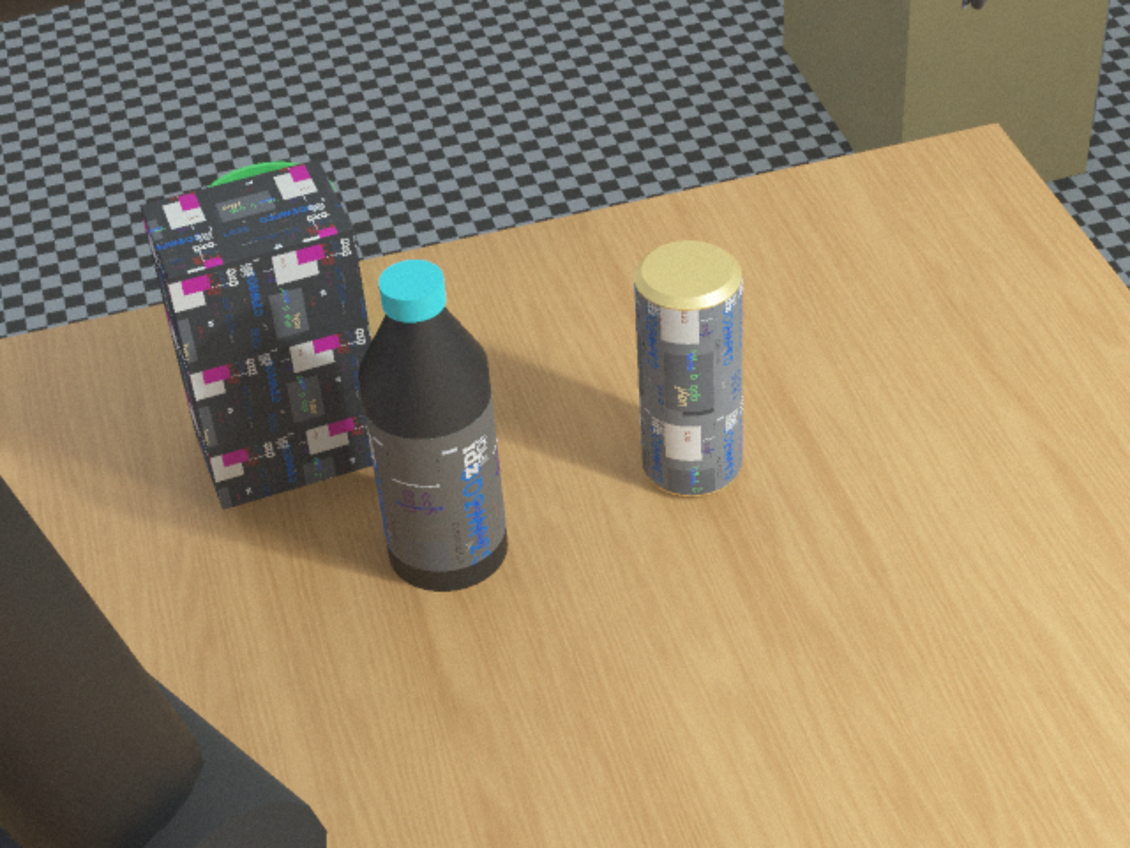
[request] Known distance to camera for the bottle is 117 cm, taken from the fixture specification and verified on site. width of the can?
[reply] around 6.1 cm
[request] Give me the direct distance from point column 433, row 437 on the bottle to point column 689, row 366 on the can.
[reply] around 16.3 cm
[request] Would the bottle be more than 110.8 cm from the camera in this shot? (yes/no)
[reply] yes
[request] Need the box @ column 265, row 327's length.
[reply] around 20.2 cm
